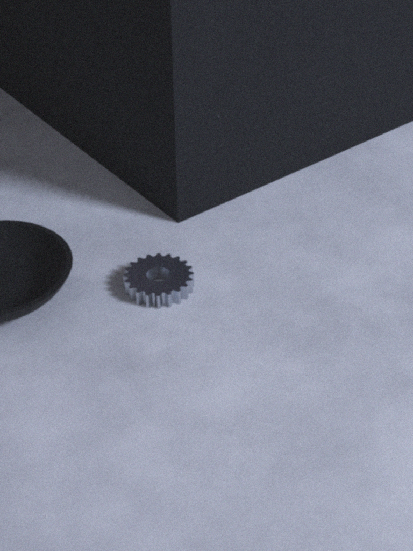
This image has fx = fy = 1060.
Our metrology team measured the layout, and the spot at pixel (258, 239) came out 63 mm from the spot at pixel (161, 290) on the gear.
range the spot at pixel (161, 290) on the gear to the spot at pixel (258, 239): 63 mm
